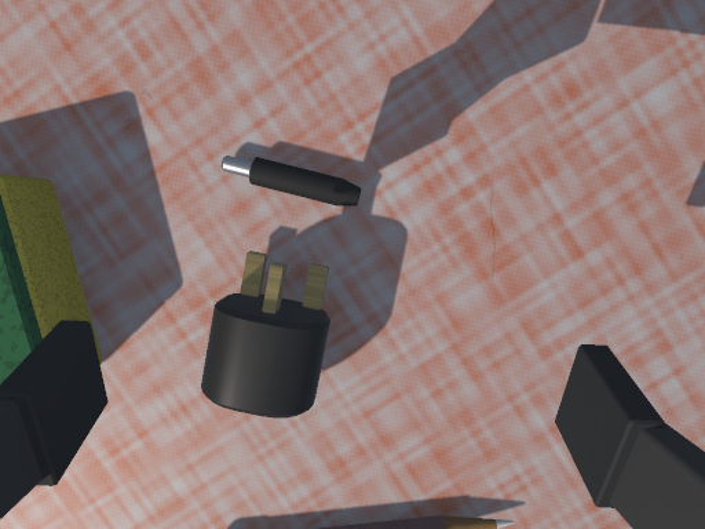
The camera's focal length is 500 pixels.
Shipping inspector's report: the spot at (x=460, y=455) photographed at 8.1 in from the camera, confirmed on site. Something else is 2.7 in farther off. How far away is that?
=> 10.8 in
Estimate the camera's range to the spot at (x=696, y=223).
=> 7.6 in
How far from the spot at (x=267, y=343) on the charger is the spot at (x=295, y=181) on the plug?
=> 2.4 in
